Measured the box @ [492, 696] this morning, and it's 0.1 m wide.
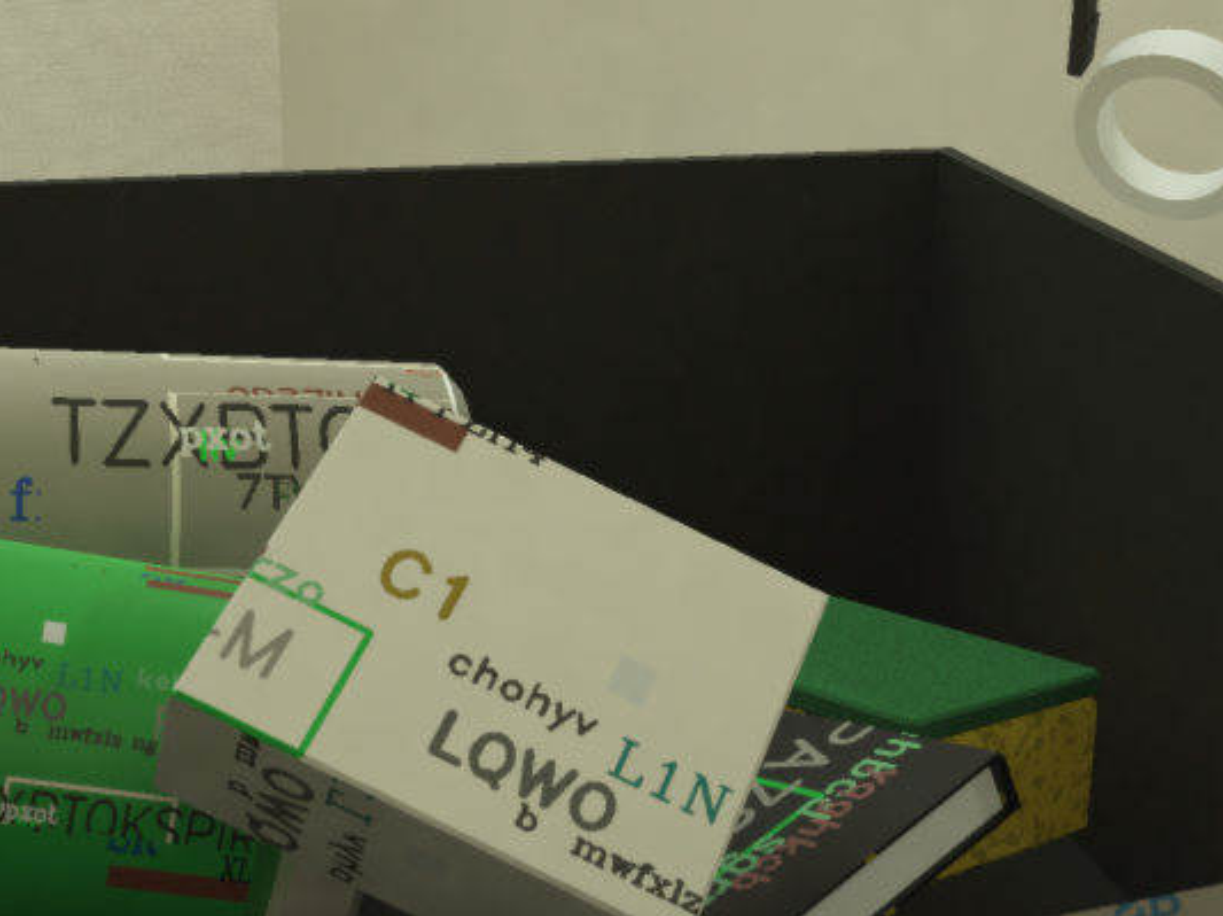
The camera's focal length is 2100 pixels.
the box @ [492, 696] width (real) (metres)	0.1
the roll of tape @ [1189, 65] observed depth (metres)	1.28
